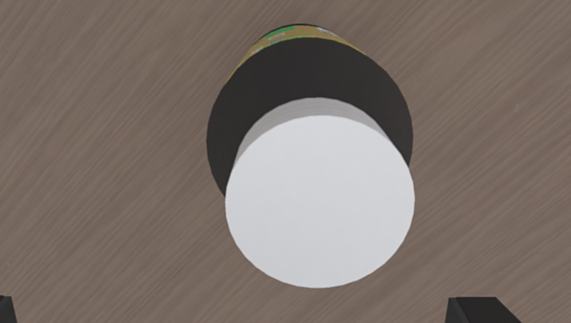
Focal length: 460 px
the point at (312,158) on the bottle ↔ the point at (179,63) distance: 112 mm
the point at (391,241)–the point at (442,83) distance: 112 mm
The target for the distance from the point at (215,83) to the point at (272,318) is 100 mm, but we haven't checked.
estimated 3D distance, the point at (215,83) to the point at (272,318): 107 mm
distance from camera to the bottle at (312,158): 71 mm
